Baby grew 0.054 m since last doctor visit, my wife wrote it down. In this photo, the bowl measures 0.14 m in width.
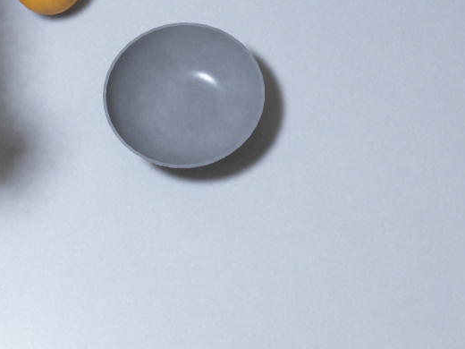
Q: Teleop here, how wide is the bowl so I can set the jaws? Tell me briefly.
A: 0.14 m
